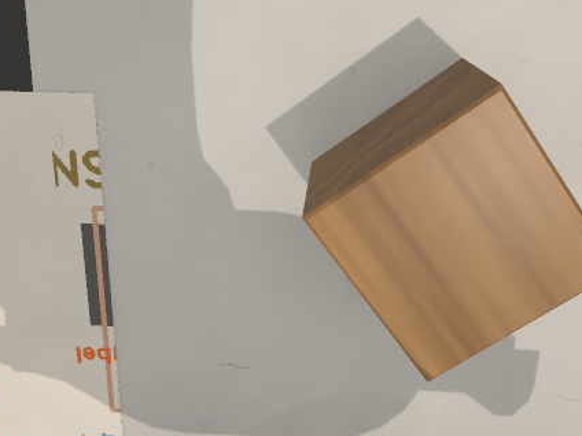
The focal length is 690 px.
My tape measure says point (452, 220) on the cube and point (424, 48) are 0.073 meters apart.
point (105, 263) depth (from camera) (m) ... 0.26
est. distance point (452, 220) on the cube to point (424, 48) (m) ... 0.073
